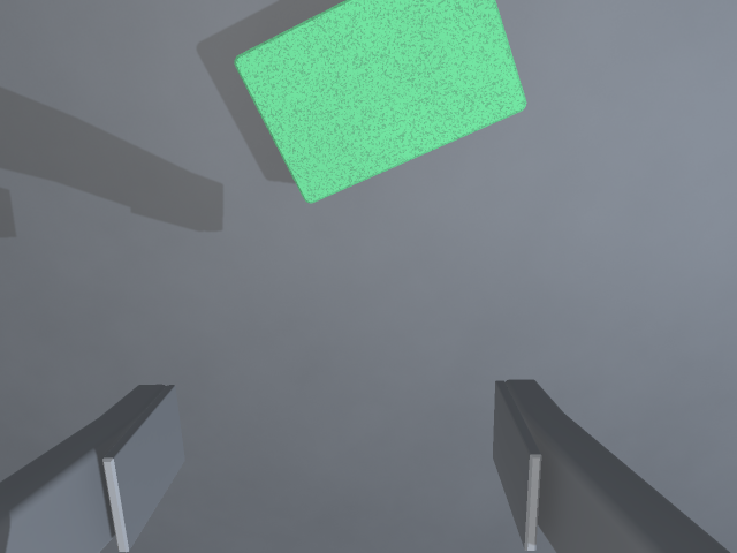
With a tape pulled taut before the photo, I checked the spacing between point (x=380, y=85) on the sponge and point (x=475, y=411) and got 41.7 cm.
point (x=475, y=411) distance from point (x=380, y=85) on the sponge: 41.7 cm.
